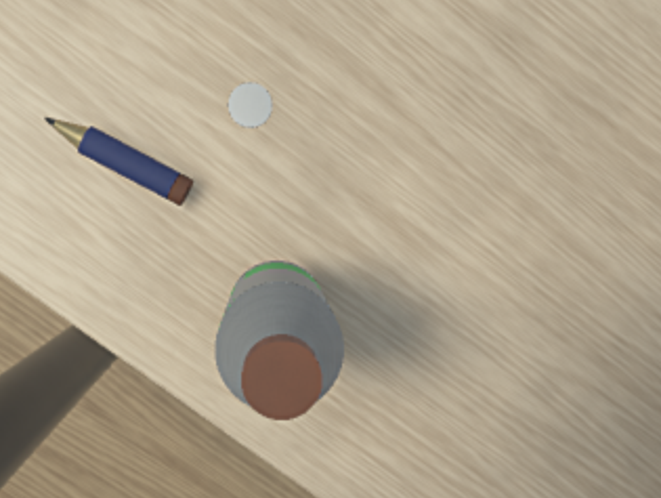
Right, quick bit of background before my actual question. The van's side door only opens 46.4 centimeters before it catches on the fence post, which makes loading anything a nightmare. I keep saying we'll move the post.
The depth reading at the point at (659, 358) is 46.1 centimeters.
